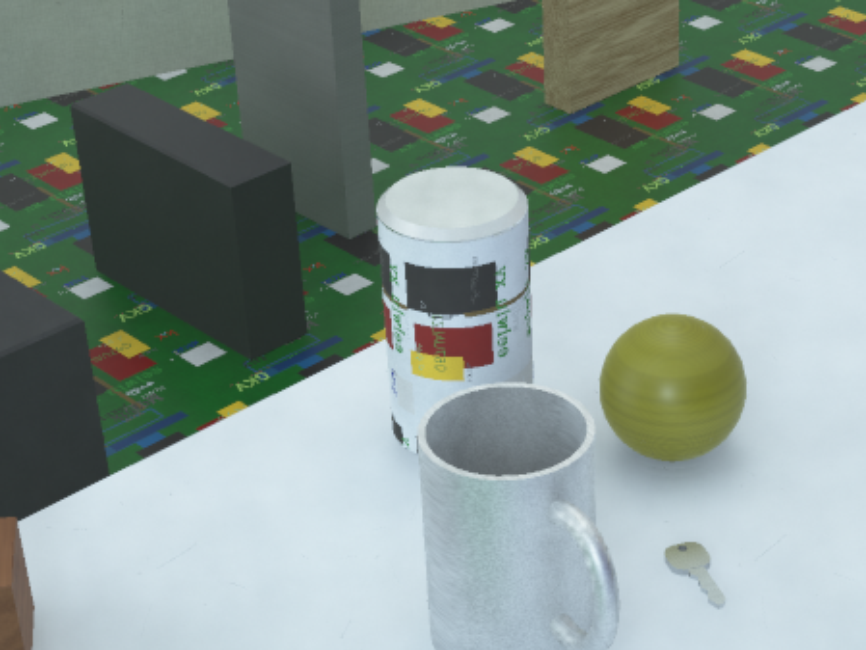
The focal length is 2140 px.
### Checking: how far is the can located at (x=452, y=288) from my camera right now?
Along the camera's viewing axis, the can located at (x=452, y=288) is 92cm out.

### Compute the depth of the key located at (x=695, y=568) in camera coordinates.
Relative to the camera, the key located at (x=695, y=568) sits at a depth of 90.7cm.

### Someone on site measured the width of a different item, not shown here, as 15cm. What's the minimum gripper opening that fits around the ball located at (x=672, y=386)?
The true width of the ball located at (x=672, y=386) is 6.4cm.

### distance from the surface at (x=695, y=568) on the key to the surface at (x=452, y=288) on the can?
A string stretched from the surface at (x=695, y=568) on the key to the surface at (x=452, y=288) on the can would measure 15.9cm.

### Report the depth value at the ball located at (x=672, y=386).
The ball located at (x=672, y=386) is at a depth of 93.4cm.

